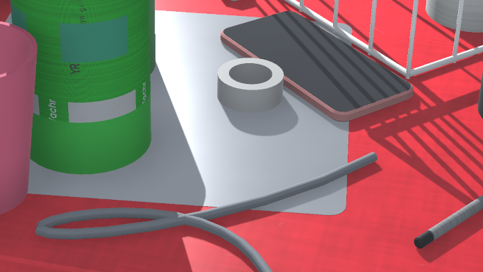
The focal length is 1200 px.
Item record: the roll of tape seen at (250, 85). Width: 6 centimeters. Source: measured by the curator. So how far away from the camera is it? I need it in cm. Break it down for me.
Real size = 6.0 cm (given)
Edges: (217, 85), (282, 85)
Apparent size = 282 - 217 = 65 px
Distance = focal length * real size / apparent size = 1200 * 6.0 / 65 = 110.8 cm
